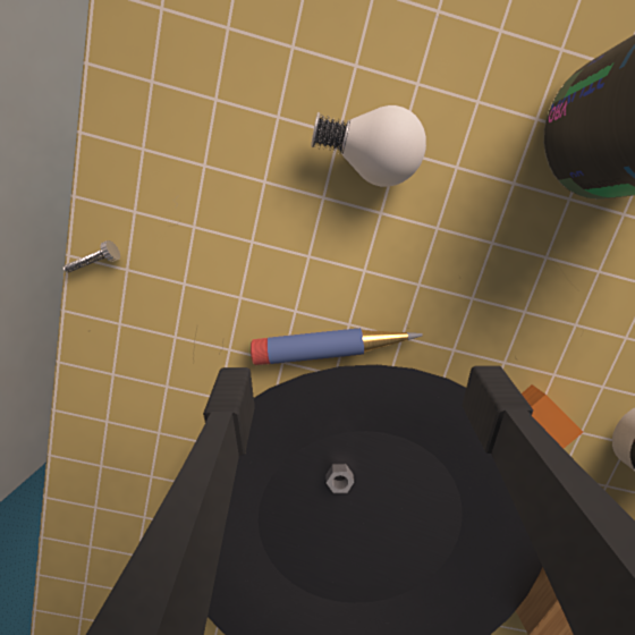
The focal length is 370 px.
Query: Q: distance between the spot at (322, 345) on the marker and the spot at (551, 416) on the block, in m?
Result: My estimate is 0.153 m.
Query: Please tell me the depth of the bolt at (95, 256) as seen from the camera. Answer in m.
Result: I'd say 0.213 m.
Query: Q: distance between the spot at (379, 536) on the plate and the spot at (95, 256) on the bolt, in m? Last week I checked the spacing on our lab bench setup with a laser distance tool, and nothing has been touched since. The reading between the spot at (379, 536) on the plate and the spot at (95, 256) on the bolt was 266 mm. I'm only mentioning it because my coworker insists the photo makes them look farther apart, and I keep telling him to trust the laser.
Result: 0.266 m
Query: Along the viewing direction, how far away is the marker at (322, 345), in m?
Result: It's 0.218 m away.
